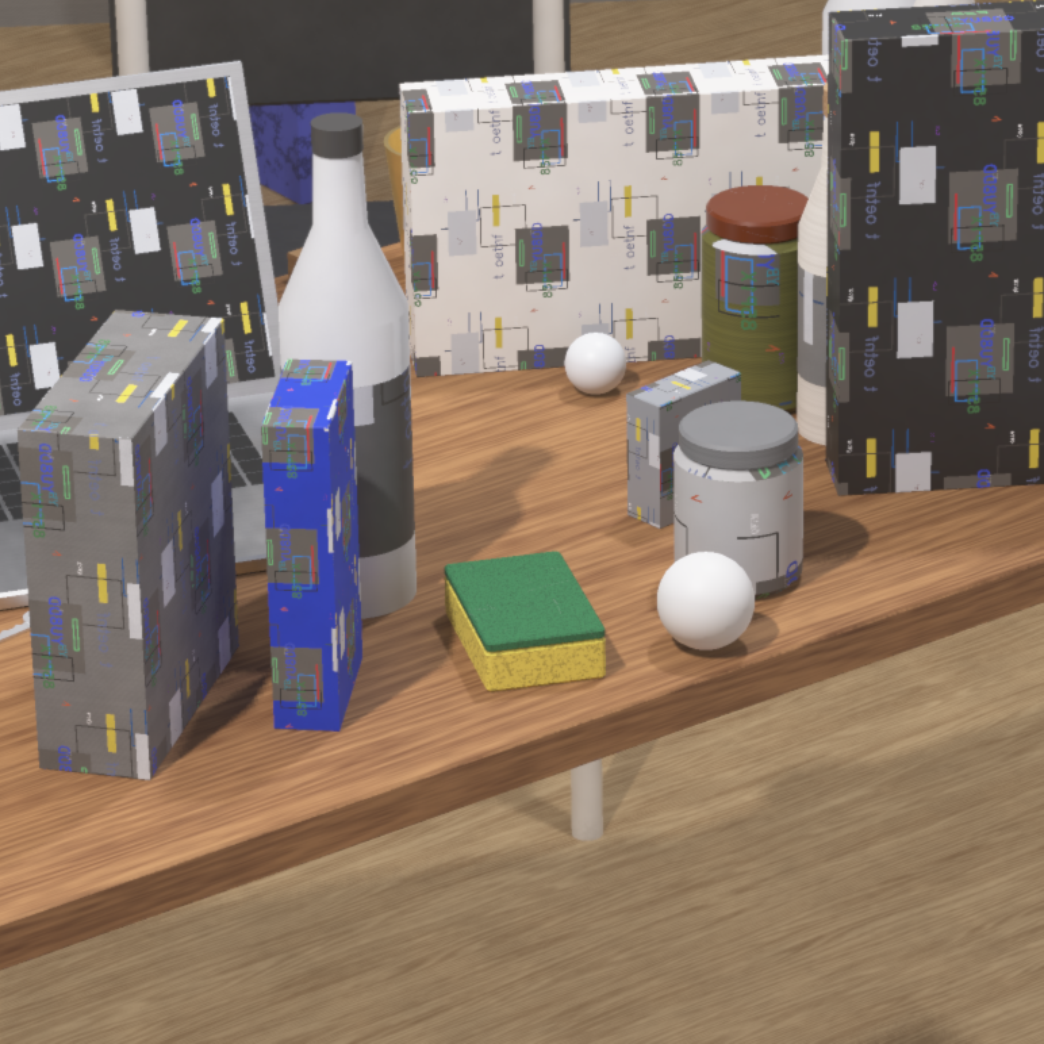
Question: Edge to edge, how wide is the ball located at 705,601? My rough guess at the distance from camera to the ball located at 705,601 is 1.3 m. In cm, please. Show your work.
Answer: Depth ≈ 291.8 cm
Edges: (671, 566), (739, 634)
Span in the image = sqrt((739 - 671)^2 + (634 - 566)^2) = 96 px
Focal length ≈ 5050 px
Actual span = depth * span in the image / focal length = 291.8 * 96 / 5050 = 5.5 cm
